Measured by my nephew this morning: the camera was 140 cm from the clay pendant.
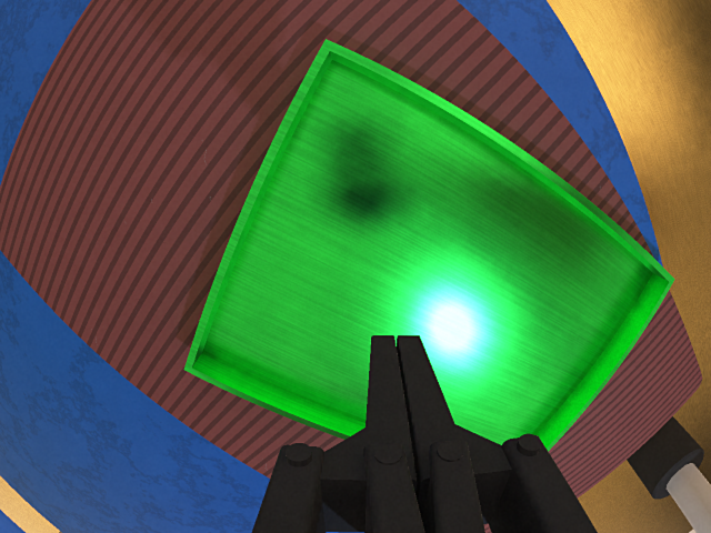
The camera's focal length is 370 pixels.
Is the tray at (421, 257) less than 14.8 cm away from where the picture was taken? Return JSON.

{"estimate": false}

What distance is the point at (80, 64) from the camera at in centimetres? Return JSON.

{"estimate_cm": 17}

